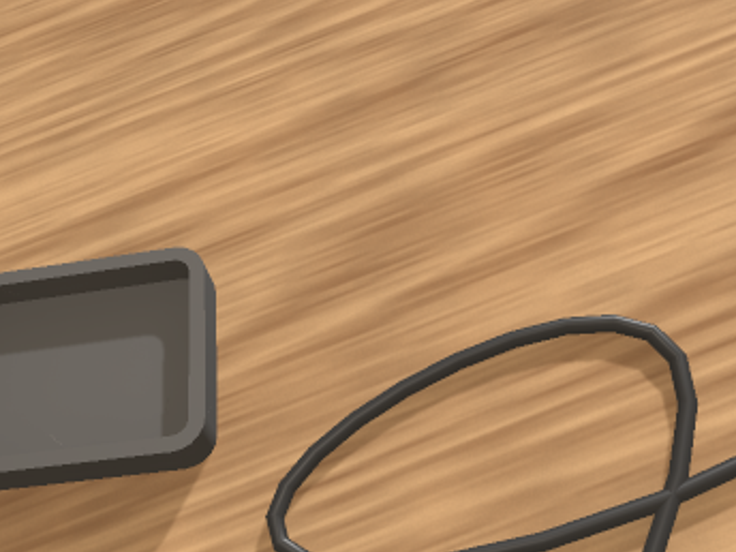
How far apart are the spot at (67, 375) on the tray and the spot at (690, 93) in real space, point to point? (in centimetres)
22.3
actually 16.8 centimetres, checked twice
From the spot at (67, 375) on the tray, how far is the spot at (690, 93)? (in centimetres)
16.8
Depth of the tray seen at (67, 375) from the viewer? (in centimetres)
21.5
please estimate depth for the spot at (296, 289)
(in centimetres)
22.3
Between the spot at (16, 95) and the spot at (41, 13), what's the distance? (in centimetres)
3.3
